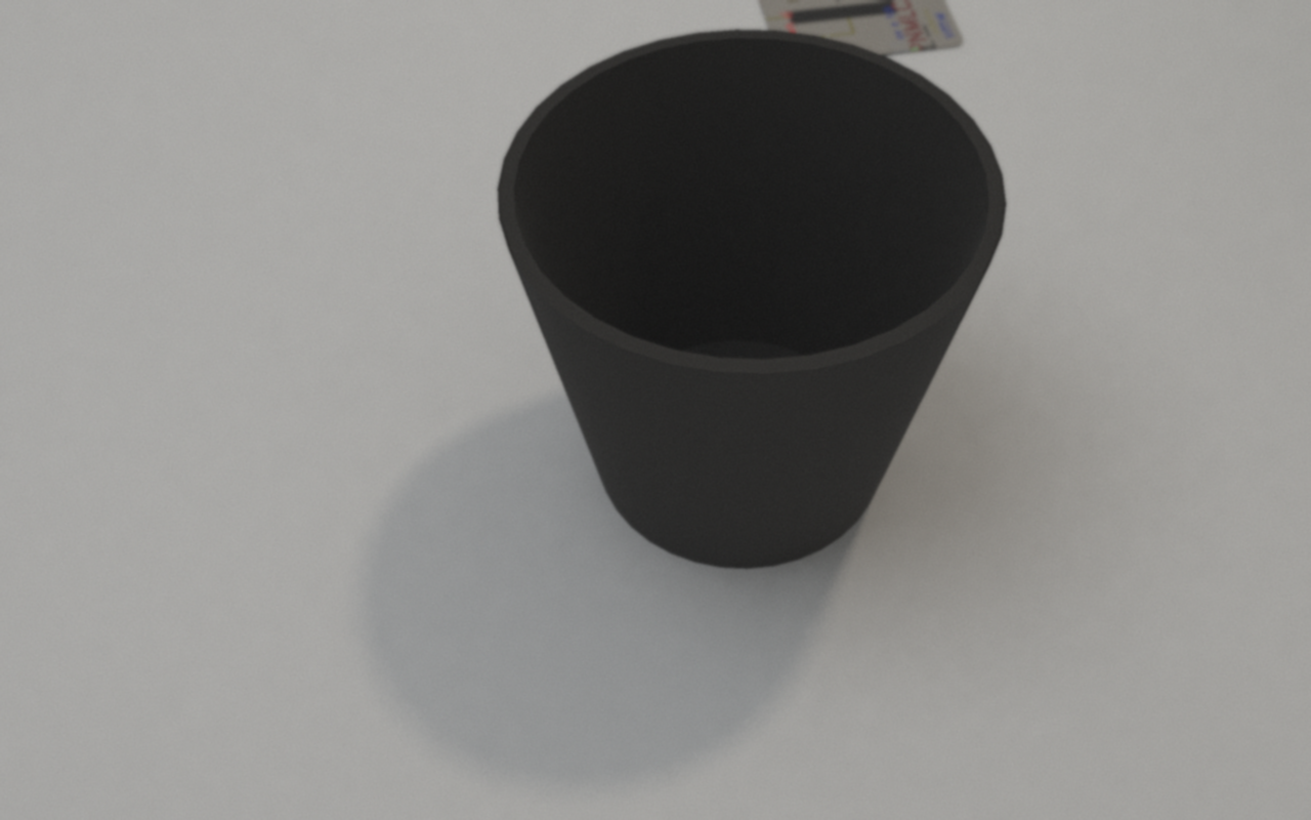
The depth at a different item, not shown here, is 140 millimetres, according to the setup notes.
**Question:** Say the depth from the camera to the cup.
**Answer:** 308 millimetres

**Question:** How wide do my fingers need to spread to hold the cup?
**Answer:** 87 millimetres

